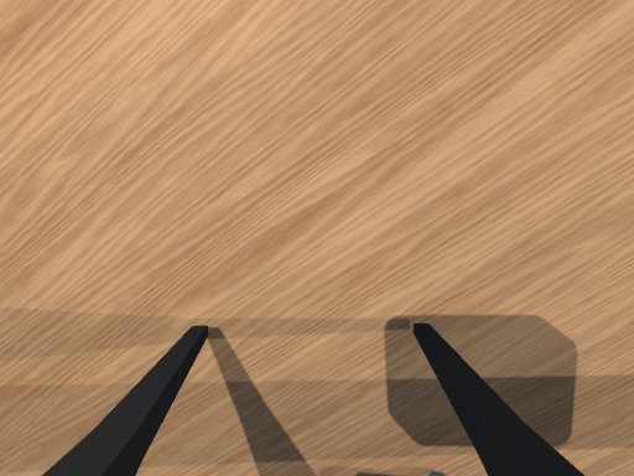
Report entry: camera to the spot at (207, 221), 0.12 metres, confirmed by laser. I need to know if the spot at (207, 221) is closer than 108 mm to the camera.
No.
